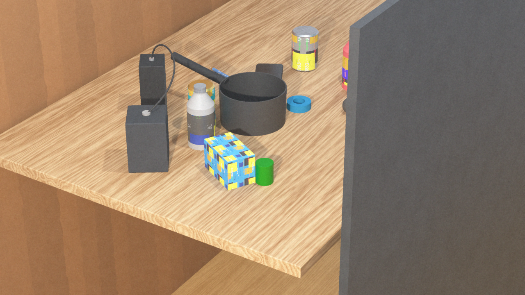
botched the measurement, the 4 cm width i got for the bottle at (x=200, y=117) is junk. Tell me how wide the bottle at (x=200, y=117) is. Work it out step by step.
Depth ≈ 260.5 cm
Edge pixels: (187, 116), (214, 116)
Apparent size = 214 − 187 = 27 px
Focal length ≈ 1090 px
Physical size = depth × apparent size ÷ focal length = 260.5 × 27 ÷ 1090 = 6.5 cm
